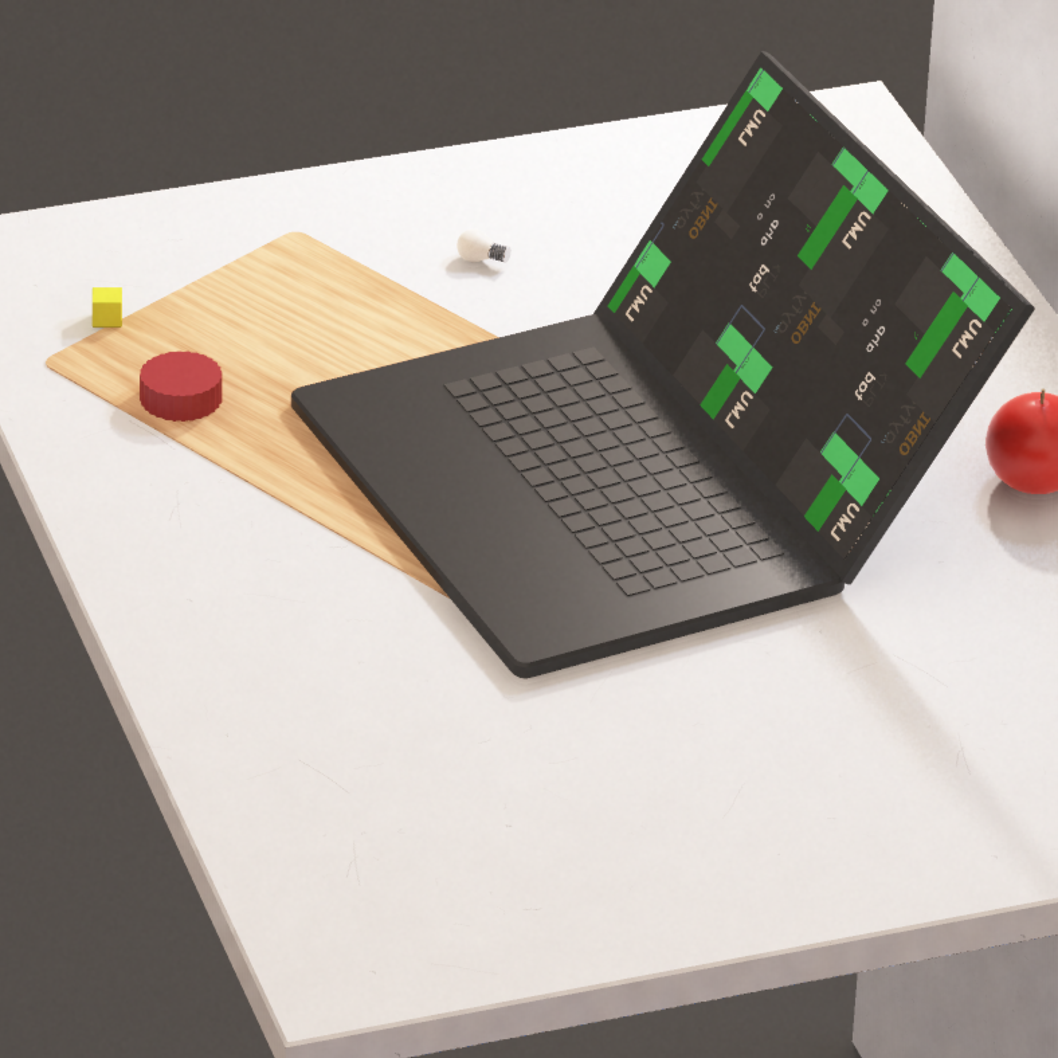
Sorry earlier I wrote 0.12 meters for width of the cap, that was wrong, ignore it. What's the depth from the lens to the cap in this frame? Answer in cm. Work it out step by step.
True size: about 5.4 cm
Opposite edges: (140, 386), (222, 386)
Apparent size = 222 - 140 = 82 px
Focal length: about 5800 px
Depth = focal length * true size / apparent size = 5800 * 5.4 / 82 = 382.0 cm
